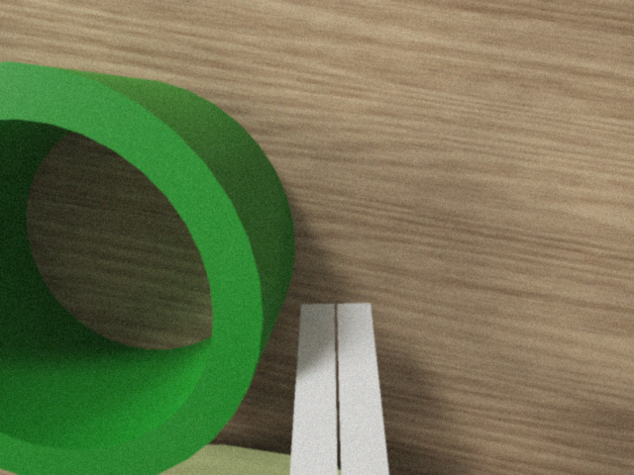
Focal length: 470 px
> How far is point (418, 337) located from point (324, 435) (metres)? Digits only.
0.06
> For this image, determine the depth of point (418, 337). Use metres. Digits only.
0.147
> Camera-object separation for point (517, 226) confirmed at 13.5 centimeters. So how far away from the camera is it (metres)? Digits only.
0.135
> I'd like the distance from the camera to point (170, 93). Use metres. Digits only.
0.115
